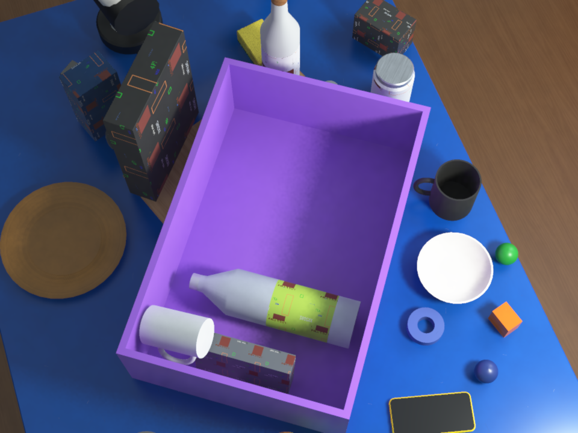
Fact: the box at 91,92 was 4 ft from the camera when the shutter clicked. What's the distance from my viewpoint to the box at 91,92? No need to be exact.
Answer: 4 ft.
